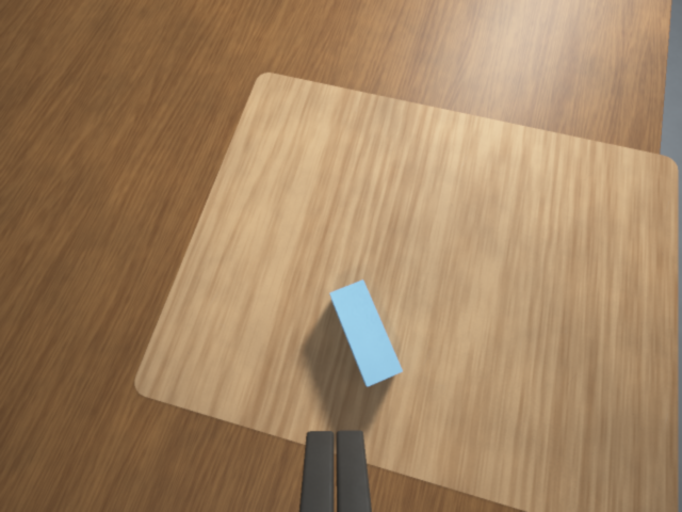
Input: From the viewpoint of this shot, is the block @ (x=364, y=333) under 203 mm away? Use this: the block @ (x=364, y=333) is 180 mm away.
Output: Yes.
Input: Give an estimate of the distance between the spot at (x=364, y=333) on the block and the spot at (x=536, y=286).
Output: Around 105 mm.
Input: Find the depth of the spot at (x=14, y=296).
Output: Around 208 mm.
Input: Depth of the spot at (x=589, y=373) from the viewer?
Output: Around 191 mm.
